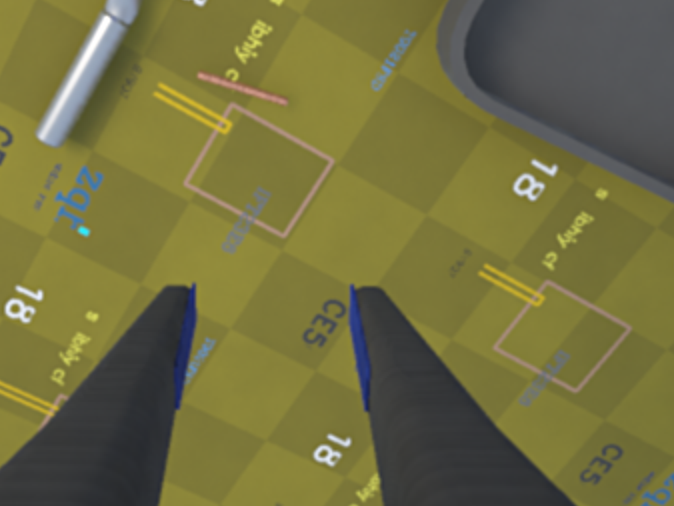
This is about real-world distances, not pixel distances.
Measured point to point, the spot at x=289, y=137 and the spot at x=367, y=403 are 7.3 inches apart.
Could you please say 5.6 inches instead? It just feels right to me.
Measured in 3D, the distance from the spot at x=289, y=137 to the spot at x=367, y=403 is 7.3 inches.
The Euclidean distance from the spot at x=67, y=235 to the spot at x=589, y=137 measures 8.3 inches.
